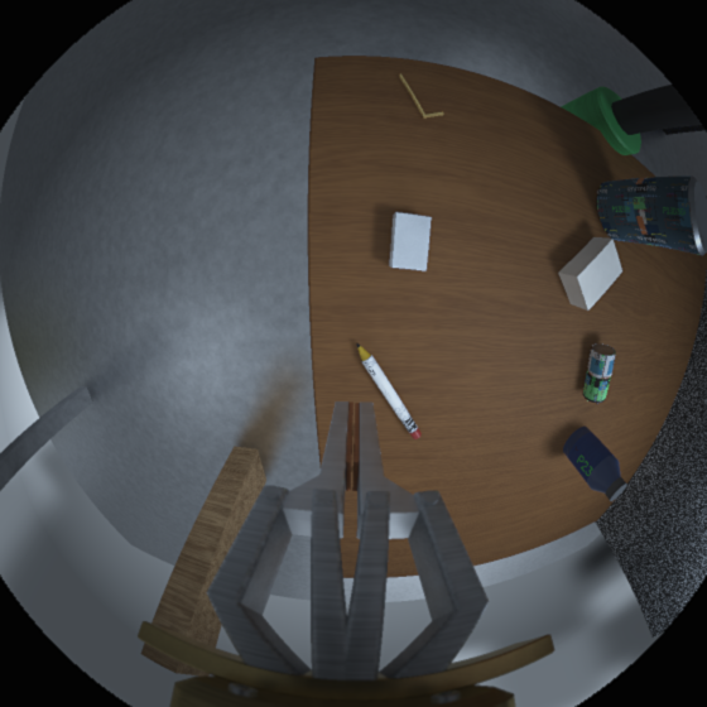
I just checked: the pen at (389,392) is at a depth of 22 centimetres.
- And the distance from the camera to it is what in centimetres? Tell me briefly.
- 22 centimetres from the camera.
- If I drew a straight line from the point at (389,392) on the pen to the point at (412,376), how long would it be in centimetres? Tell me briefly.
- Straight line: 2.5 centimetres.
